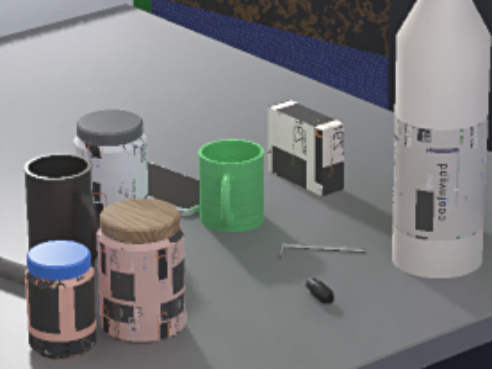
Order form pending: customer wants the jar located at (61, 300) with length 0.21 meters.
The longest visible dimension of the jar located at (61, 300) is 0.11 meters.
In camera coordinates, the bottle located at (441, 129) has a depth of 2.09 meters.
